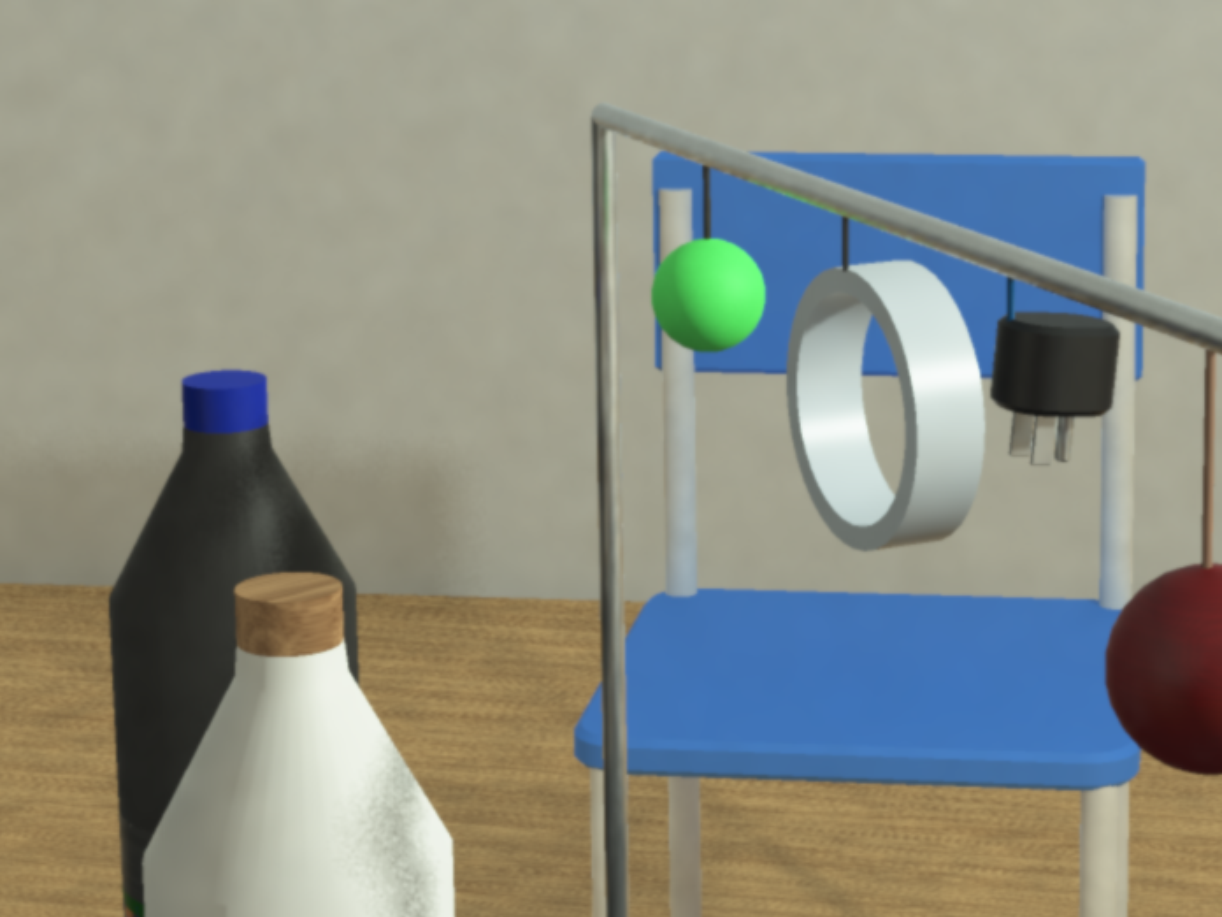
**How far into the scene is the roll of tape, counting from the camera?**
approx. 1.101 metres

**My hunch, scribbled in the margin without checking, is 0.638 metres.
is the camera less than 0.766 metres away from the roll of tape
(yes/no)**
no

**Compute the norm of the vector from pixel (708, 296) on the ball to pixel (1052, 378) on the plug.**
approx. 0.217 metres

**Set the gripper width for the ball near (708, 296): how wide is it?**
approx. 0.039 metres

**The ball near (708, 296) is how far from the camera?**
approx. 1.216 metres

